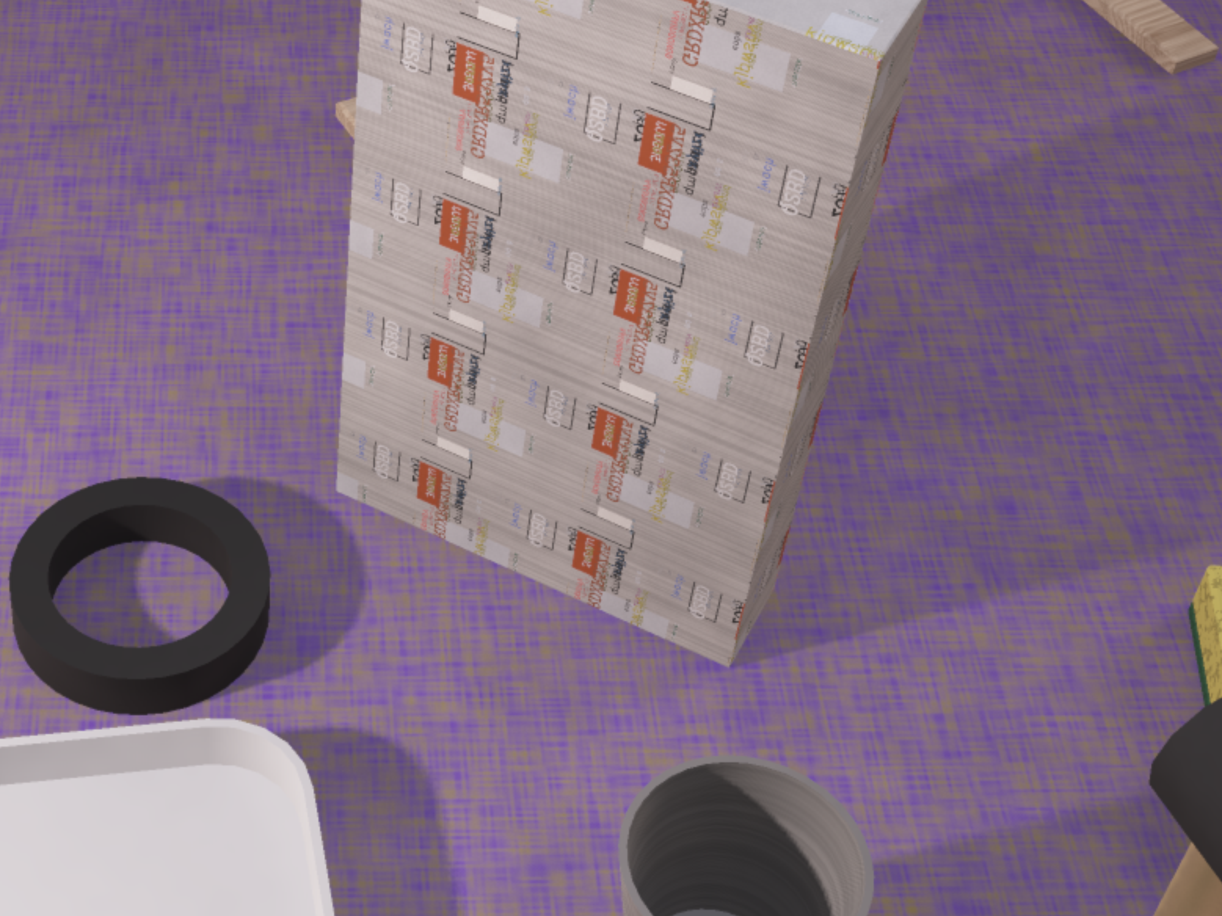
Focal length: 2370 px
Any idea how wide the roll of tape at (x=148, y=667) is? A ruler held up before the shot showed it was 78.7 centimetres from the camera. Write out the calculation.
Depth ≈ 78.7 cm, as given
Edges: (10, 596), (269, 596)
Span in pixels = 269 - 10 = 259 px
Real span = depth · span in pixels / focal length = 78.7 · 259 / 2370 = 8.6 cm
